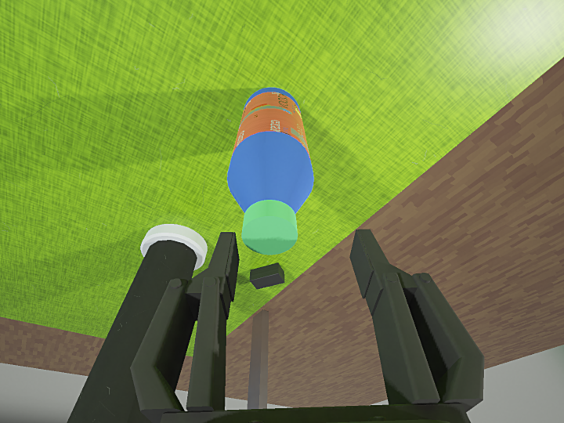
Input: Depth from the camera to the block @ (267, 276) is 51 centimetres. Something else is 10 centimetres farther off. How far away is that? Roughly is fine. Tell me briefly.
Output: It works out to 61 centimetres.
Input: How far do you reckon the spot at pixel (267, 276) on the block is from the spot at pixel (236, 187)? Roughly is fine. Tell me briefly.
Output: I get 34 centimetres.
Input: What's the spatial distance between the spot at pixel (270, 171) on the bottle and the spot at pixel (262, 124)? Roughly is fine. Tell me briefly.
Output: 6 centimetres
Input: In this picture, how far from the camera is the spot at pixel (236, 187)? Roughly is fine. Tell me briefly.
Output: The depth is 20 centimetres.
